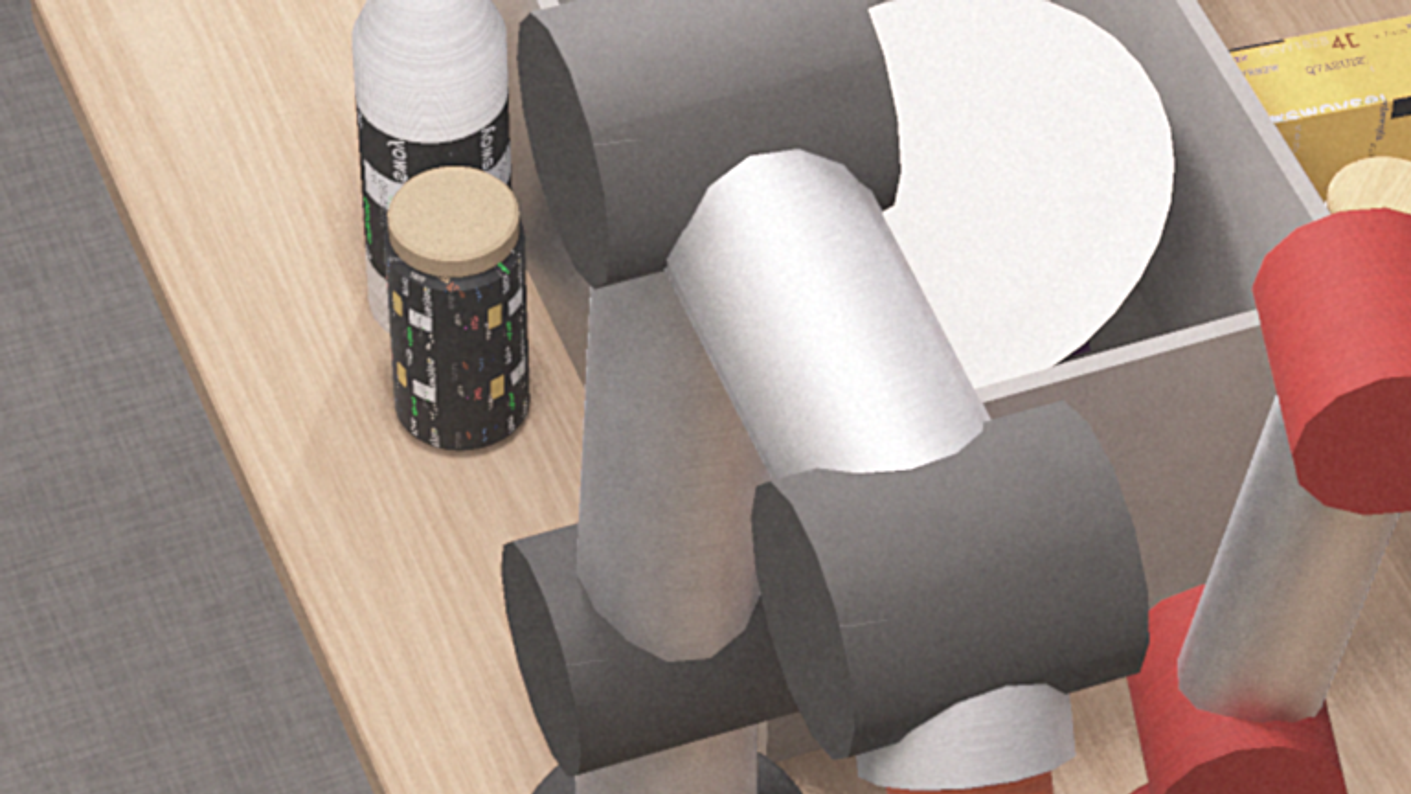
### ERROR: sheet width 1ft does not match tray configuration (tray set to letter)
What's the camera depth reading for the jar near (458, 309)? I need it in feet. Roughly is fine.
Estimated at 8ft.

